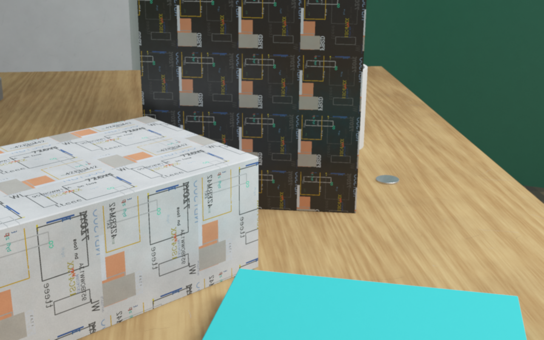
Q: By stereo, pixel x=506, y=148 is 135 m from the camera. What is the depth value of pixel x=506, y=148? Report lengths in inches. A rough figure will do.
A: 135 m can't be right. It looks like about 135 in.
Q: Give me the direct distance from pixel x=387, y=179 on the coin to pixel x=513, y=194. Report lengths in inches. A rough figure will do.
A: 5 in
